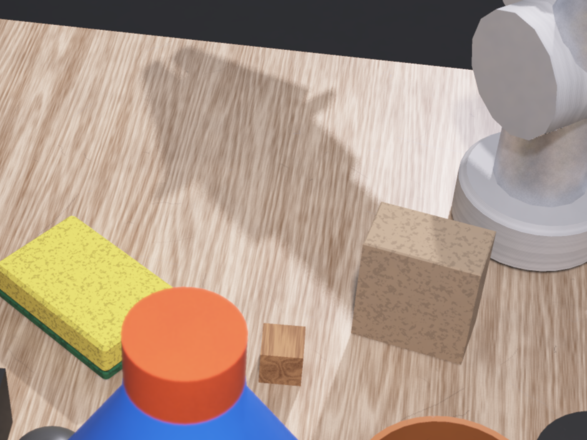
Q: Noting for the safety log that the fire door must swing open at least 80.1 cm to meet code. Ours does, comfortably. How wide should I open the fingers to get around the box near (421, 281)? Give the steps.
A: Depth ≈ 70.0 cm
Edges: (360, 267), (480, 298)
Span in pixels = √((480 − 360)² + (298 − 267)²) = 124 px
Focal length ≈ 1390 px
Real span = depth × span in pixels ÷ focal length = 70.0 × 124 ÷ 1390 = 6.2 cm
